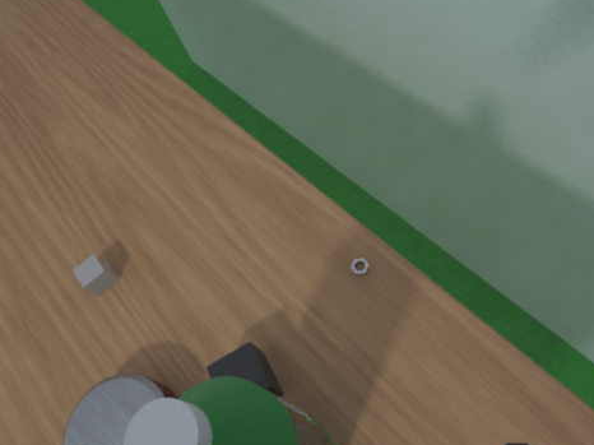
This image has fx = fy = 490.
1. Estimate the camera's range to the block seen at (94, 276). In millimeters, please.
Approx. 430 millimetres
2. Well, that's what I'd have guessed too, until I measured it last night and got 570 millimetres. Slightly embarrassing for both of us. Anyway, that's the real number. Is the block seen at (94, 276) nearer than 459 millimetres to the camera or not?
No
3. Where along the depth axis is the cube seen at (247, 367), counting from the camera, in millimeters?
Approx. 457 millimetres
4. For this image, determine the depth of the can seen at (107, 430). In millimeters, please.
Approx. 463 millimetres
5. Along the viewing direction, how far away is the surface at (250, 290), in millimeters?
Approx. 549 millimetres
